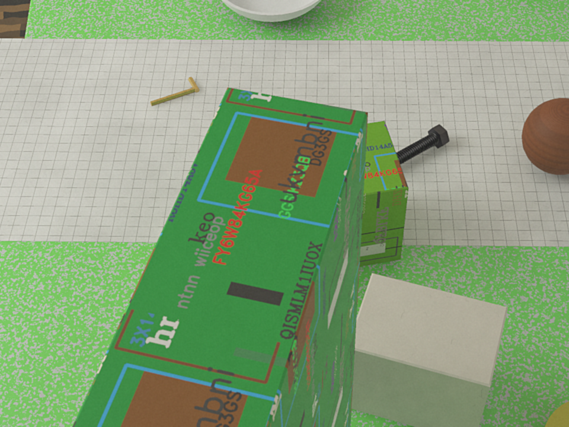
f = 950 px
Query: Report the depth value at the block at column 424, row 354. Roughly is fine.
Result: 53 cm.
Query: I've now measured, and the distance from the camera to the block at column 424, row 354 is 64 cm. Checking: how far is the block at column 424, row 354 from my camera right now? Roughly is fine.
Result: 64 cm.
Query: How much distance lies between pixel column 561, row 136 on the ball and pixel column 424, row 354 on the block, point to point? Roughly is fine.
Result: 27 cm.
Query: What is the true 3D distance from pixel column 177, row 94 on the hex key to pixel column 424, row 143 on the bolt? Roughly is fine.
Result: 25 cm.
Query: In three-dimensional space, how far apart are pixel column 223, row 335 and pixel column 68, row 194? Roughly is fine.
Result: 53 cm.
